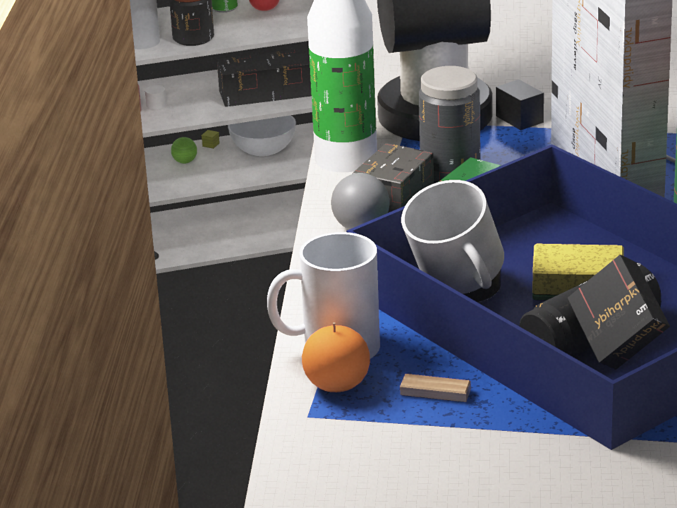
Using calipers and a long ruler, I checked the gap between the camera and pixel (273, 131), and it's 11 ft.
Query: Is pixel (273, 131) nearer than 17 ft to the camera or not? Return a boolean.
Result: true
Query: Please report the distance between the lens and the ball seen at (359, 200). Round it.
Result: 6 ft.
